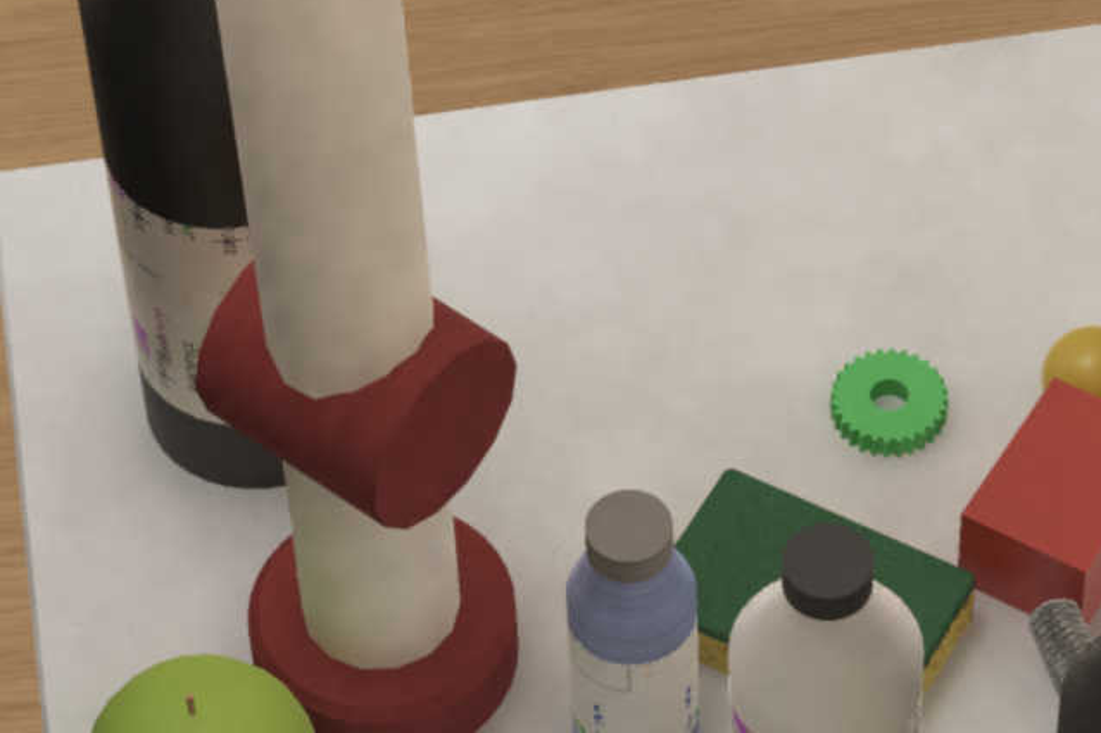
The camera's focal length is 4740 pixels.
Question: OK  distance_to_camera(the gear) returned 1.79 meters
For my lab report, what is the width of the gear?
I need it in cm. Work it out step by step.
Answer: Depth = 179.0 cm (as stated)
Opposite edges: (830, 403), (946, 403)
Span in pixels = 946 - 830 = 116 px
Physical span = depth × span in pixels / focal length = 179.0 × 116 / 4740 = 4.4 cm
